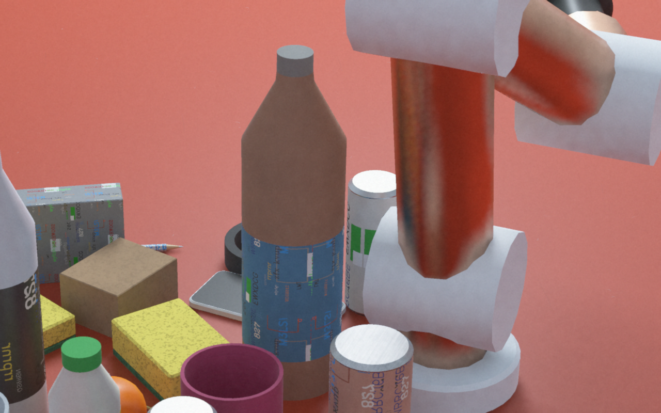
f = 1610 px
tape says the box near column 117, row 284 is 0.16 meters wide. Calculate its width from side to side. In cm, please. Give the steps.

True size = 16.0 cm, as given
Answer: 16.0 cm
